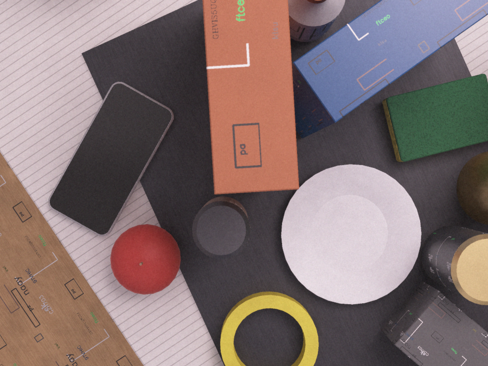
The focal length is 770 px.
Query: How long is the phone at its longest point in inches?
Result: Approximately 6.1 in
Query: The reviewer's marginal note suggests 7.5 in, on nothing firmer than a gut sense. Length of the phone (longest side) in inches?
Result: Approximately 6.1 in
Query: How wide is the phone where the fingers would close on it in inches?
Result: Approximately 3 in
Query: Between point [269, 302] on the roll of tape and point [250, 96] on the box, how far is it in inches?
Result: Approximately 14.1 in
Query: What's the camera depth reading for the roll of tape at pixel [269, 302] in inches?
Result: Approximately 31.7 in
